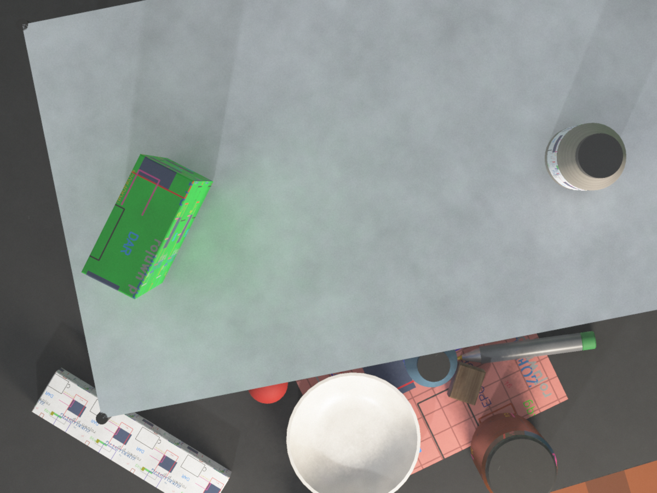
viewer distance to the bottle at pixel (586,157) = 114.5 centimeters
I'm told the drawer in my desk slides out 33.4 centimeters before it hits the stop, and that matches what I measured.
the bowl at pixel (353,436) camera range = 169.3 centimeters
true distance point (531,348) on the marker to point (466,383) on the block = 7.3 centimeters
